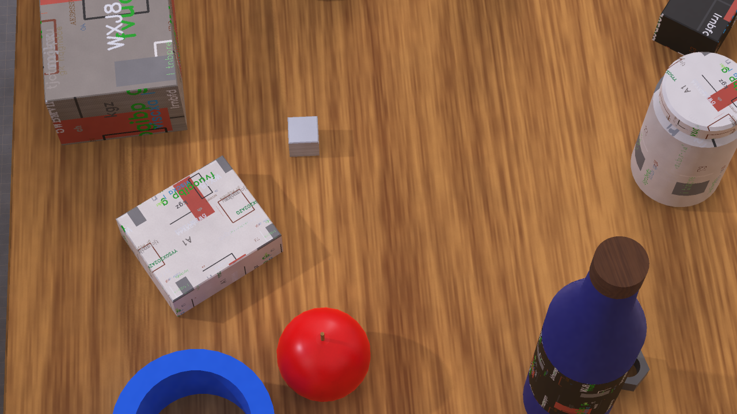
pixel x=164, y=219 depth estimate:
1019 millimeters
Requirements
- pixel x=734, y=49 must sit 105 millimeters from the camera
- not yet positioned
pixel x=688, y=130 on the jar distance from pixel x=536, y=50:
188 millimeters
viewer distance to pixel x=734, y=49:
1116 millimeters
